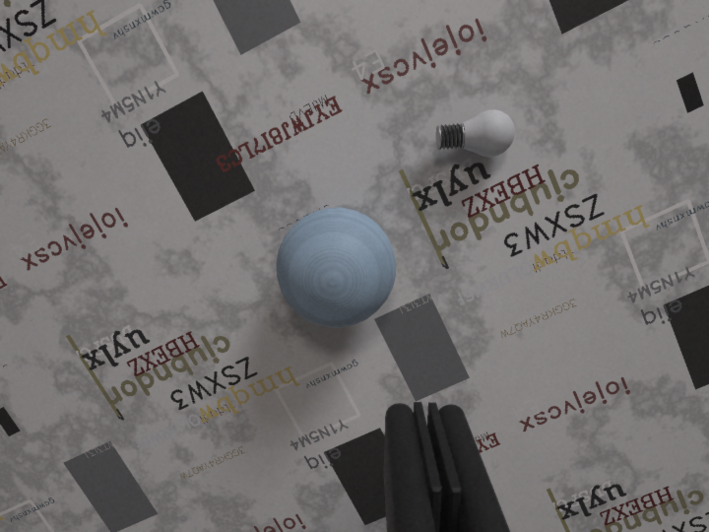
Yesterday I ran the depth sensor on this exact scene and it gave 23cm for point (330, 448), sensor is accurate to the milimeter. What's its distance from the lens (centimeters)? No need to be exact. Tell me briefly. Measured from the camera, point (330, 448) is 23cm away.
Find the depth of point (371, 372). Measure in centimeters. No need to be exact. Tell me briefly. The distance between the lens and point (371, 372) is 22cm.
